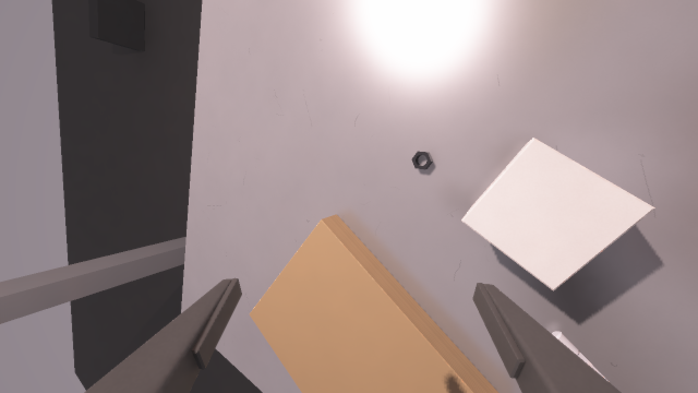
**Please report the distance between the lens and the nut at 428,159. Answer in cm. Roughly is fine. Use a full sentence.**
The range from the camera to the nut at 428,159 is 20 cm.

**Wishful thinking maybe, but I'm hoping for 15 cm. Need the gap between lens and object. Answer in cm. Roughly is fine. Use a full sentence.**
The nut at 428,159 has a depth from the camera of 20 cm.

